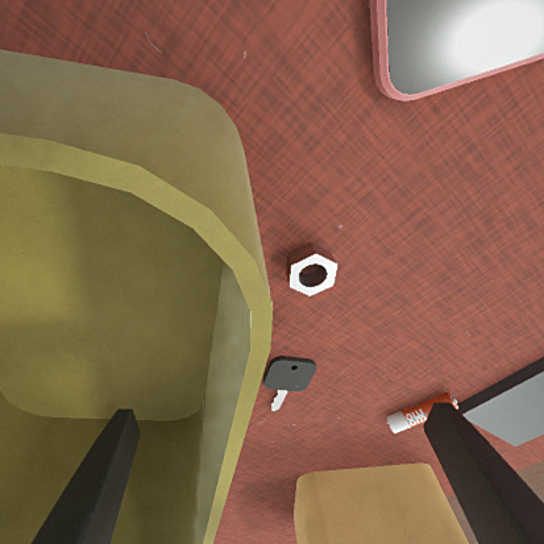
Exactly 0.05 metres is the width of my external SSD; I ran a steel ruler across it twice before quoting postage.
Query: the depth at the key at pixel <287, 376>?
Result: 0.185 metres
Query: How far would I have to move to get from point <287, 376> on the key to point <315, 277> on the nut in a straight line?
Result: 0.073 metres
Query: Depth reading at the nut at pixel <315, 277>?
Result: 0.142 metres
